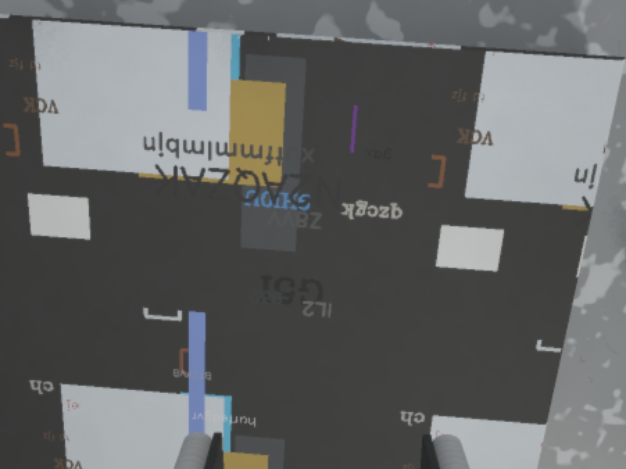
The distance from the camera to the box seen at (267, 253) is 15.3 cm.
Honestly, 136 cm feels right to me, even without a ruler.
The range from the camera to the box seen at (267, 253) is 15.3 cm.
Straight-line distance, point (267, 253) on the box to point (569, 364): 10 cm.
